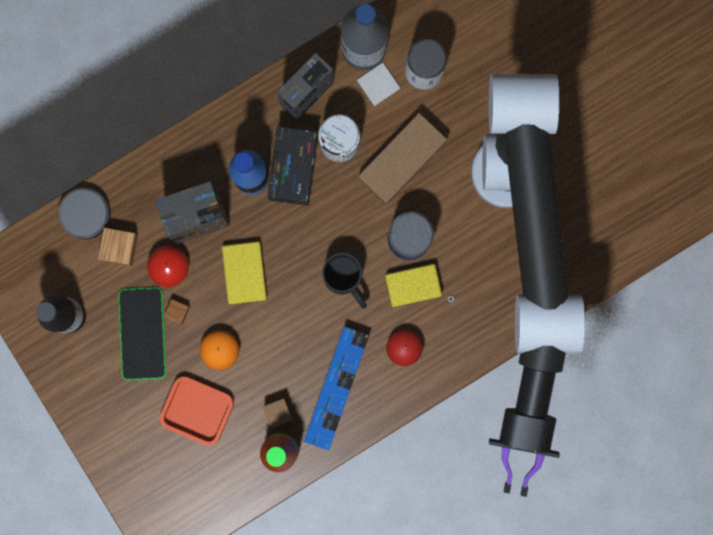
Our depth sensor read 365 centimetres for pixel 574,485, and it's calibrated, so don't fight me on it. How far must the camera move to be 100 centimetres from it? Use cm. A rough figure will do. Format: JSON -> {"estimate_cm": 265}
